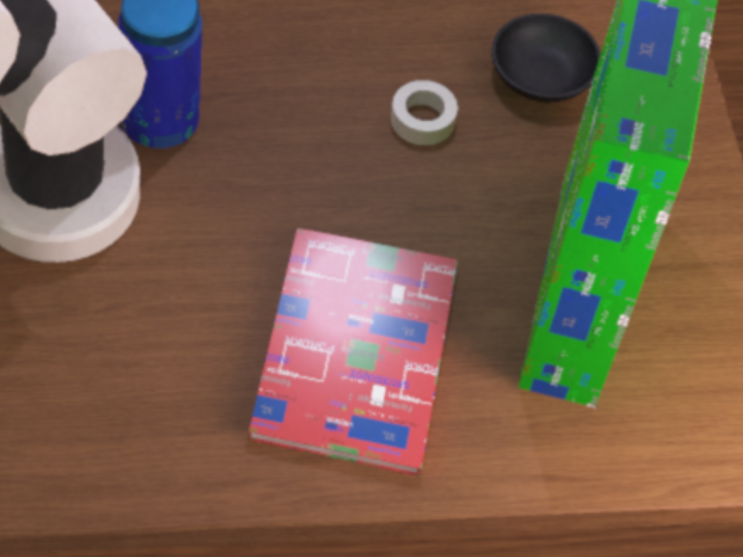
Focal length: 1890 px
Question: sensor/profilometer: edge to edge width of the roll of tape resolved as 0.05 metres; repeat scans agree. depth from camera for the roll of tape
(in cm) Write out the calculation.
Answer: Actual size = 5.0 cm, as given
Edge pixels: (392, 112), (455, 112)
Apparent size = 455 - 392 = 63 px
Distance from the camera = focal length · actual size / apparent size = 1890 · 5.0 / 63 = 150.0 cm
